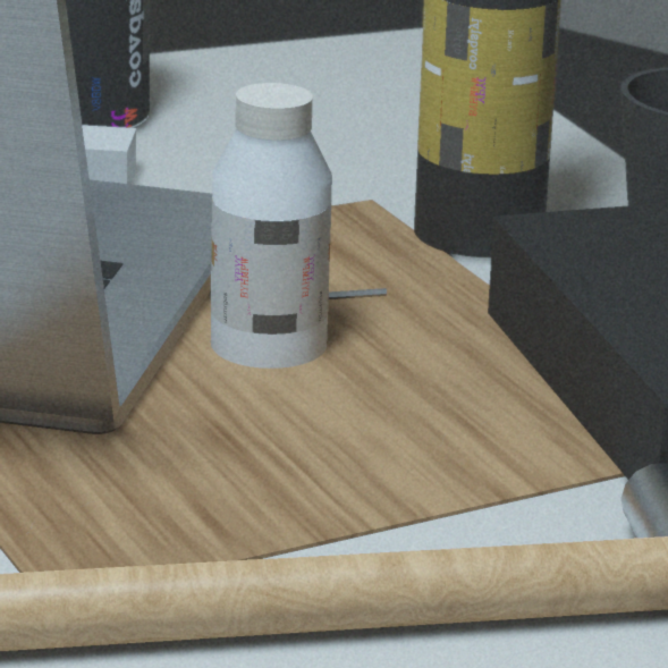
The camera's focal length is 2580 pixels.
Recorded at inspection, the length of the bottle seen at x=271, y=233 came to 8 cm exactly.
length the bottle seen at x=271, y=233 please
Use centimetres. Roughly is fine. 8
